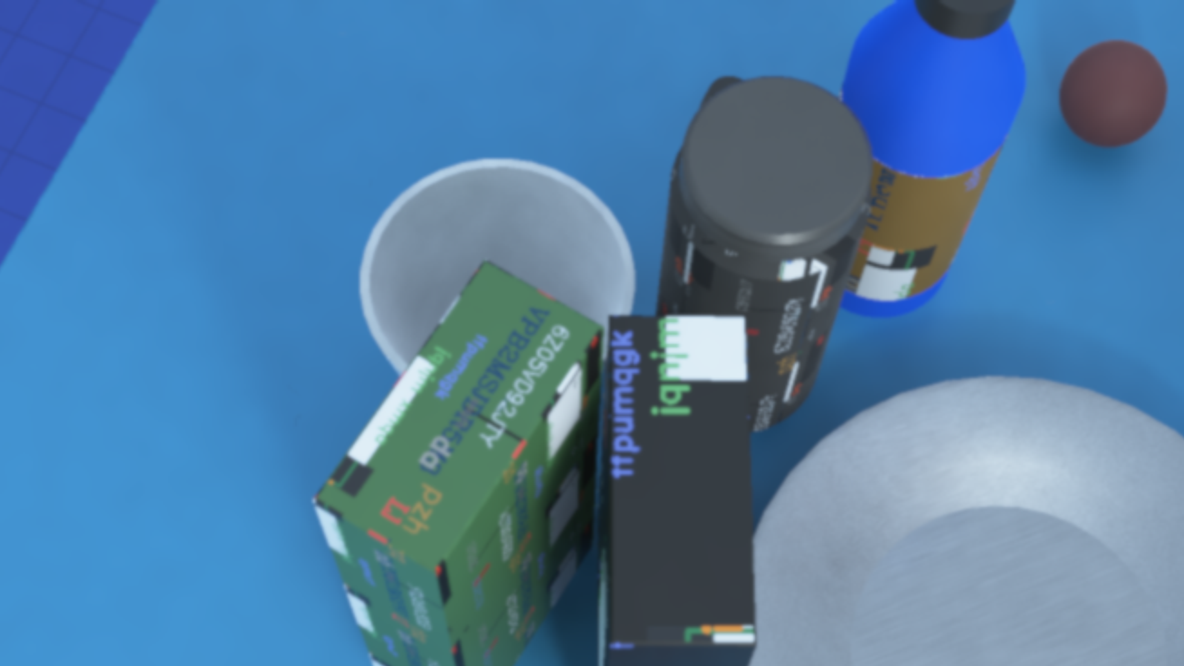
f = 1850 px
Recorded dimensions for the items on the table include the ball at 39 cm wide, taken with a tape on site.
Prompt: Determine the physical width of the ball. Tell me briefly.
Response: I think there's been a mix-up: it looks like 39 mm, not 39 cm.

